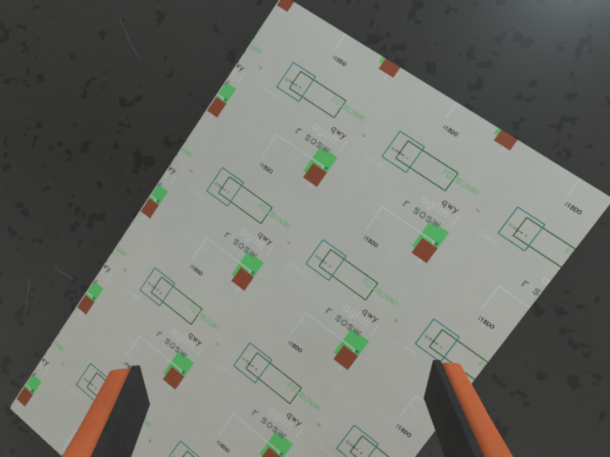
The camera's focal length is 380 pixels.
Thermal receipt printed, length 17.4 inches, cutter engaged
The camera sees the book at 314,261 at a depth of 6.1 inches.
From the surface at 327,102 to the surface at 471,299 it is 3.7 inches.
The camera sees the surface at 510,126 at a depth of 6.2 inches.
